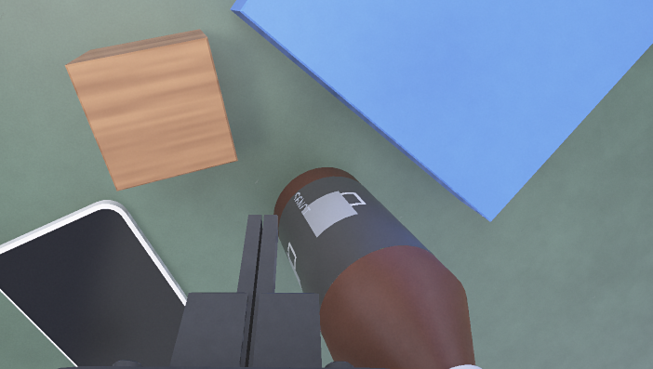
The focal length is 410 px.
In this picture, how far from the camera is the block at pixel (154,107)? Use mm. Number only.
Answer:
154
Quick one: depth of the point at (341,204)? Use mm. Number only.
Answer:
203
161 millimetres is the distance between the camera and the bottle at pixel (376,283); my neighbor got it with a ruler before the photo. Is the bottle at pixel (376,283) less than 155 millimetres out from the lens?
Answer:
No
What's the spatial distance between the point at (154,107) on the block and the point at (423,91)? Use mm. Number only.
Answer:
136
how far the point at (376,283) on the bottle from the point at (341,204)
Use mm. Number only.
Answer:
61
